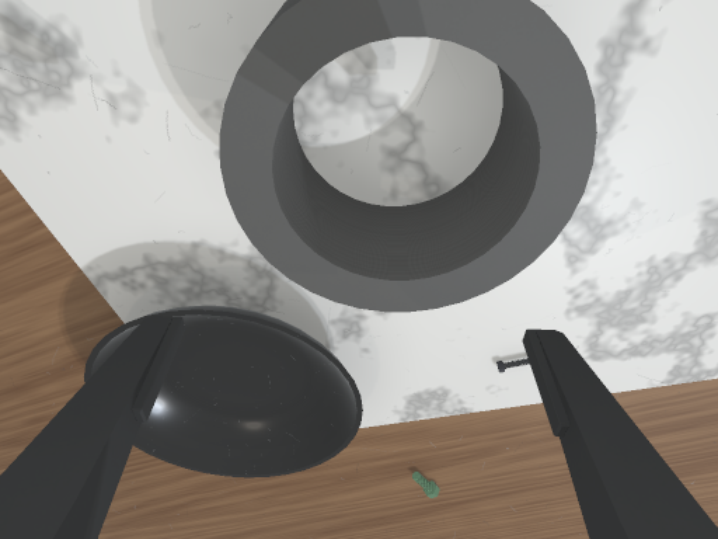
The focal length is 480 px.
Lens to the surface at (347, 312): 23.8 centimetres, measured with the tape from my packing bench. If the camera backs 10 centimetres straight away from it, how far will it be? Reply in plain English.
That comes to 33.8 centimetres.

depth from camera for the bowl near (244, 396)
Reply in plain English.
That's 27.6 centimetres.

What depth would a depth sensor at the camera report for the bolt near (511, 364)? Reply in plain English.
Depth: 25.4 centimetres.

